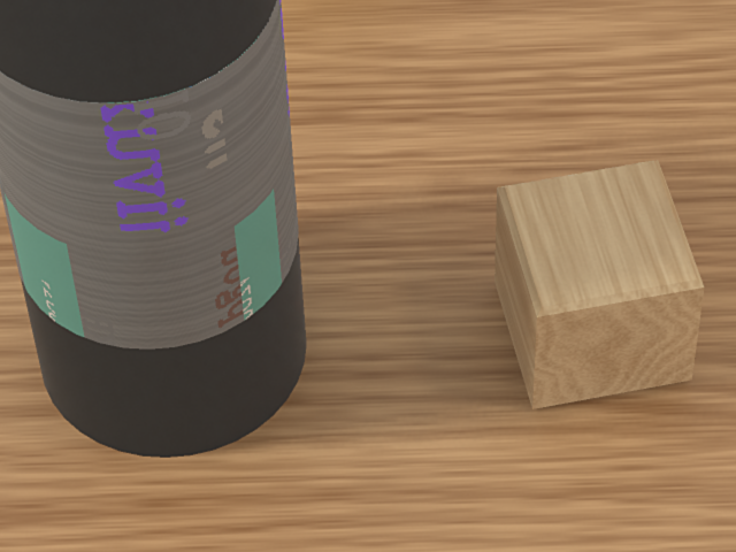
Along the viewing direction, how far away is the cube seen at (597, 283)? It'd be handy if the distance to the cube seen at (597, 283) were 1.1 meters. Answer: 0.518 meters
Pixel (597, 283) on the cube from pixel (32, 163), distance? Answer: 0.124 meters
